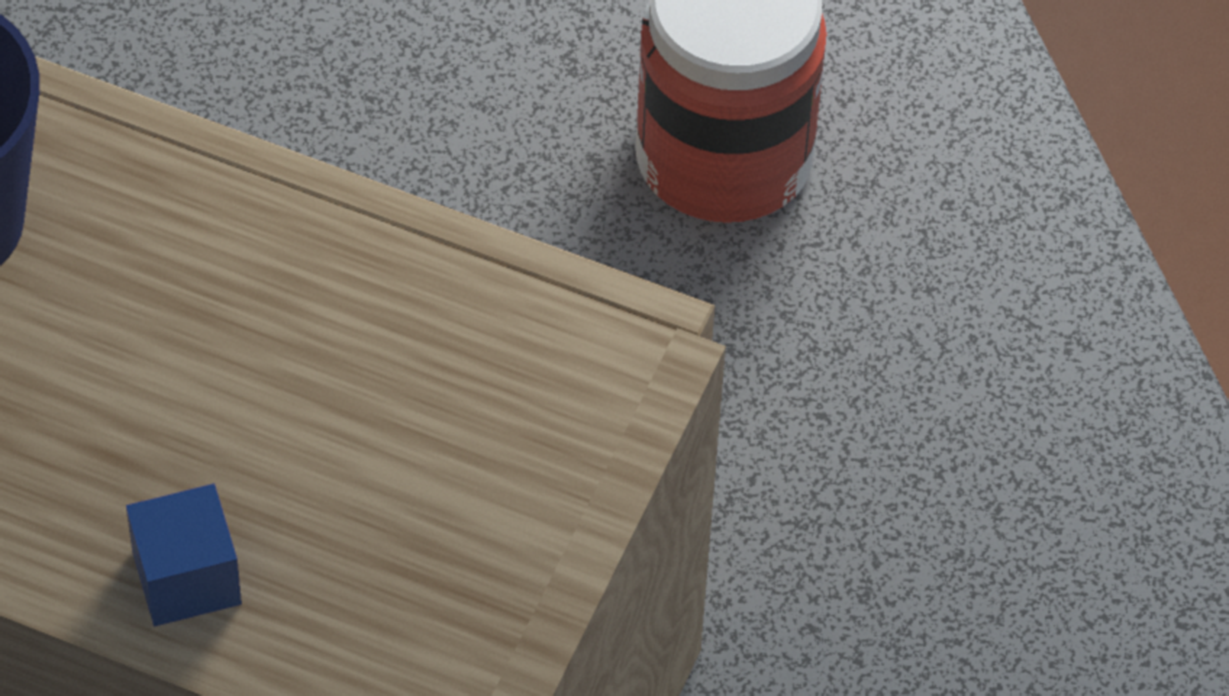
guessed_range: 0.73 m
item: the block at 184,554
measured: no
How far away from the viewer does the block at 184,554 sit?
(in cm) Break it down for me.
Physical size ≈ 3.1 cm
Edge pixels: (137, 566), (233, 542)
Size in pixels = √((233 - 137)² + (566 - 542)²) = 99 px
Focal length ≈ 4340 px
Depth = focal length · physical size / size in pixels = 4340 · 3.1 / 99 = 135.9 cm
